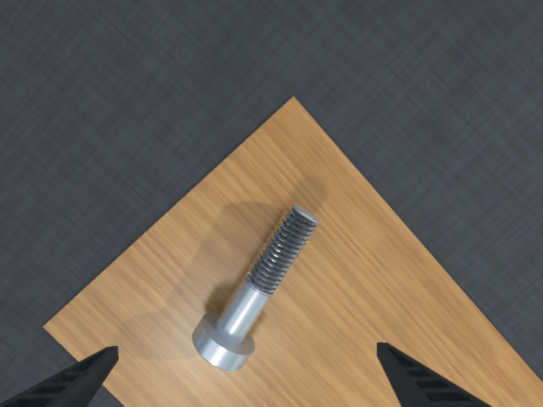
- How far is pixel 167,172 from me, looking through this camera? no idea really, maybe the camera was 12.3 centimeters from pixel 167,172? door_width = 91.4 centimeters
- 26.4 centimeters
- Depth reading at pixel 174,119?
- 25.8 centimeters
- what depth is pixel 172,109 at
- 25.7 centimeters
